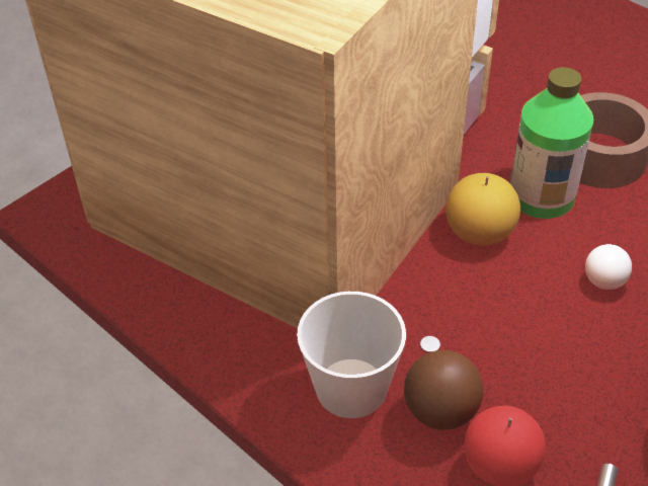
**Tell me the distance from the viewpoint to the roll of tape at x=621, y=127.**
42.9 inches

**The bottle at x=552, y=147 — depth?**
37.5 inches

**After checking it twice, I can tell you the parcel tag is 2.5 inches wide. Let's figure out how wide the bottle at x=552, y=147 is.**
2.7 inches

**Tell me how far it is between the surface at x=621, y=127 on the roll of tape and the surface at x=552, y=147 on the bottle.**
7 inches

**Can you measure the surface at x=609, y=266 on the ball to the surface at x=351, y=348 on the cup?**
10 inches

